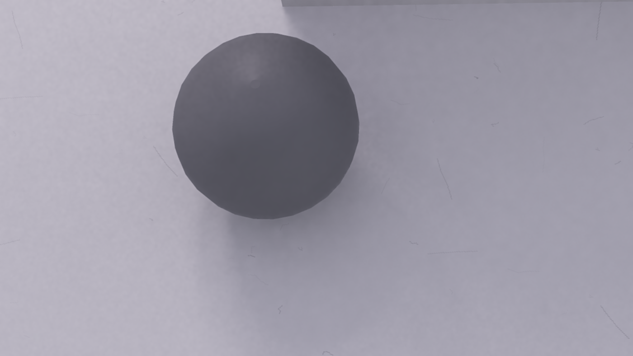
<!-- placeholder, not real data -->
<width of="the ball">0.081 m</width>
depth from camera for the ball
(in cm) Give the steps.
Actual size ≈ 5.6 cm
Opposite edges: (174, 143), (357, 108)
Size in the image = √((357 − 174)² + (143 − 108)²) = 186 px
Focal length ≈ 2370 px
Depth = focal length × actual size ÷ size in the image = 2370 × 5.6 ÷ 186 = 71.4 cm
